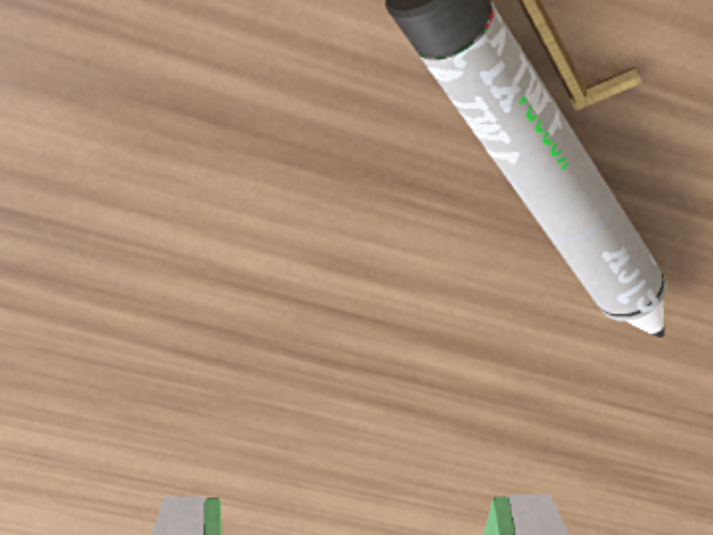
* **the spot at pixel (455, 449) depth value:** 36 centimeters
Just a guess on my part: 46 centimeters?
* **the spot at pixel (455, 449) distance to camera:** 36 centimeters
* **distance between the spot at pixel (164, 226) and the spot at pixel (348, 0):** 8 centimeters
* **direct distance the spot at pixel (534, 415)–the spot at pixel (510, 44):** 15 centimeters
